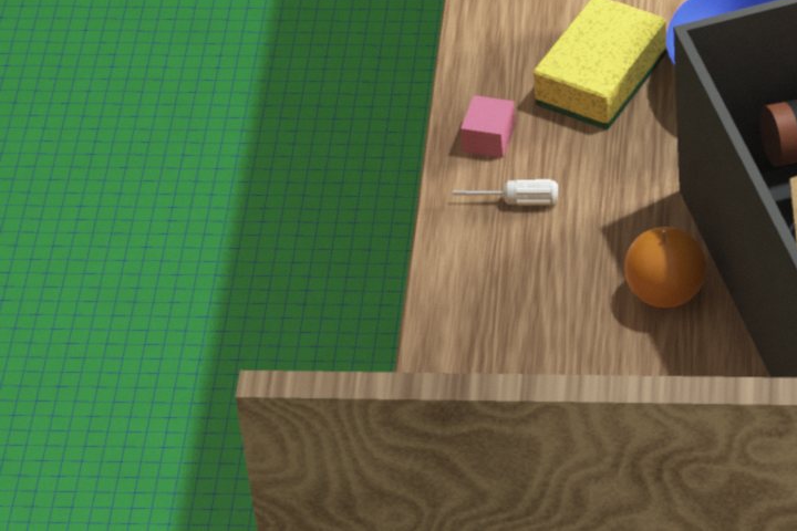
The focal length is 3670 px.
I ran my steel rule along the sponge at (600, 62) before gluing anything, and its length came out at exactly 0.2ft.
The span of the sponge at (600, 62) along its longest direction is 0.2ft.
